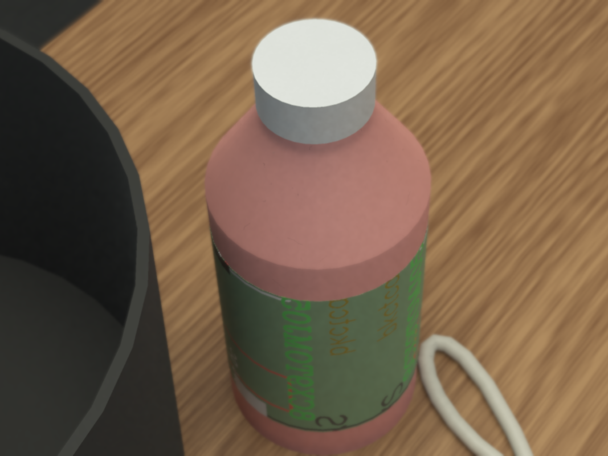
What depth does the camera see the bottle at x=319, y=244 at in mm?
about 323 millimetres
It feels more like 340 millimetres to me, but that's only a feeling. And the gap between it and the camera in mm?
about 323 millimetres
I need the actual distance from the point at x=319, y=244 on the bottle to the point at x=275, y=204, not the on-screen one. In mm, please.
about 15 millimetres
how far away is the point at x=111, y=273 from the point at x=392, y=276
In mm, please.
about 109 millimetres
